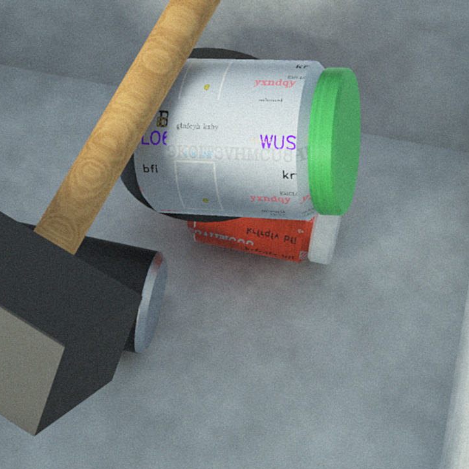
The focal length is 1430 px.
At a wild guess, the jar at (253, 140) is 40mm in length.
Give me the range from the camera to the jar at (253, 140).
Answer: The jar at (253, 140) is at a depth of 770mm.
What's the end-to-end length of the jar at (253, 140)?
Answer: The span of the jar at (253, 140) along its longest direction is 126mm.
